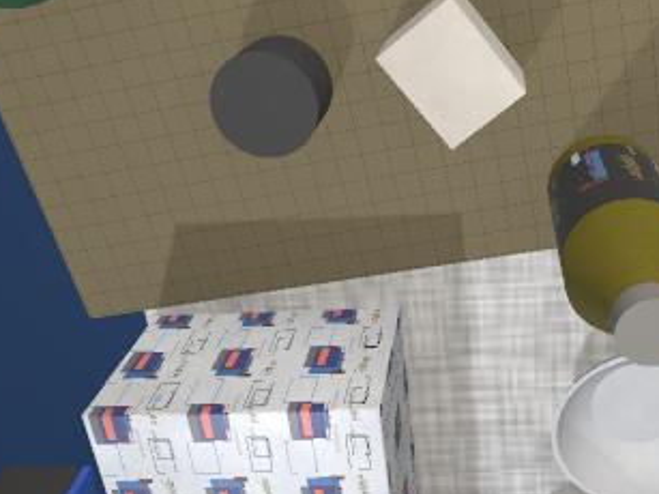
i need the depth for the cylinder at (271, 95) 39 centimeters
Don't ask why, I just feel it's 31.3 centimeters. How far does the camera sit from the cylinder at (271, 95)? 39 centimeters
